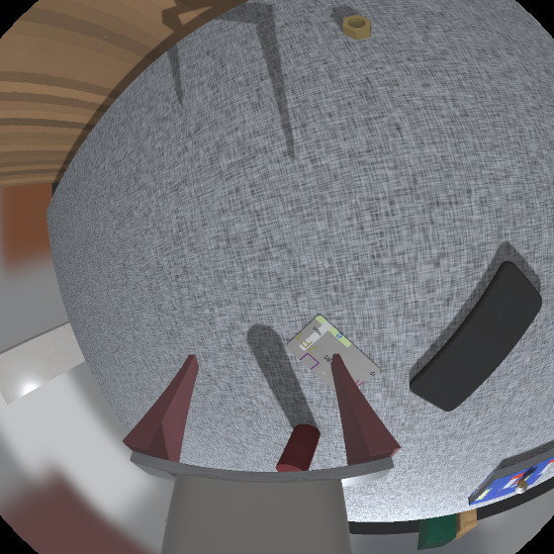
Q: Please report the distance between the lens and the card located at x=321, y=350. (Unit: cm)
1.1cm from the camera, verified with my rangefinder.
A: That 1.1cm doesn't fit this picture. I'd estimate 21.2cm.
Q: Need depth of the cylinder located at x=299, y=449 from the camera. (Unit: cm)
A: 20.6cm
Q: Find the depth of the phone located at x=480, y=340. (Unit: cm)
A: 14.2cm
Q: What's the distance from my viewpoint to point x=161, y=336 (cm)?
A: 30.5cm
